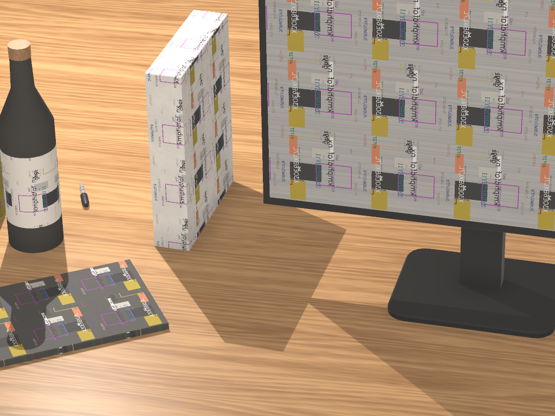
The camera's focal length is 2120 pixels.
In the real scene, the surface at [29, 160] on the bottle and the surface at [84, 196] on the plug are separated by 0.2 m, point to point.
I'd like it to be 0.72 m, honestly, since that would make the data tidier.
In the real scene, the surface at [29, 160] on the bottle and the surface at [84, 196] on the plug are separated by 0.2 m, point to point.
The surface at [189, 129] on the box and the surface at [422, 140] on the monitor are 0.33 m apart.
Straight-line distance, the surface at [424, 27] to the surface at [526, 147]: 0.2 m.
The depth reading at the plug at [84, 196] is 3.02 m.
